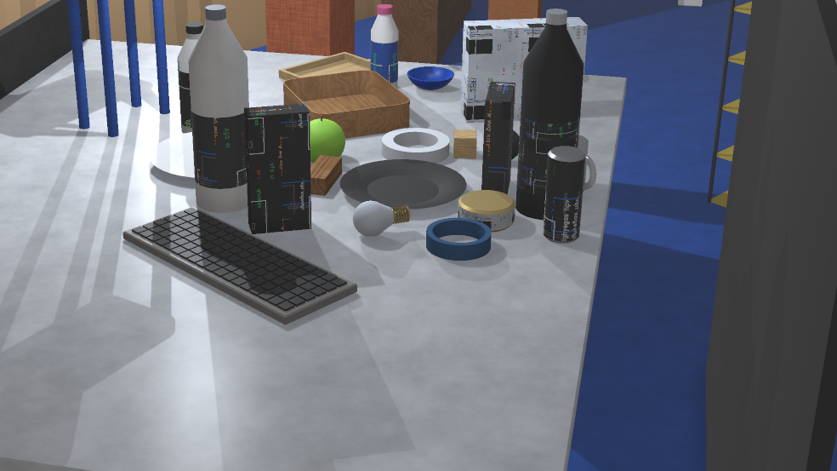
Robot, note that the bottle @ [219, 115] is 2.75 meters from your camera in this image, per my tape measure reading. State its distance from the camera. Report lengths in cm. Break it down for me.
Distance from the camera ≈ 275.0 cm (your figure)
There's nothing to calculate: the depth is 275.0 cm.
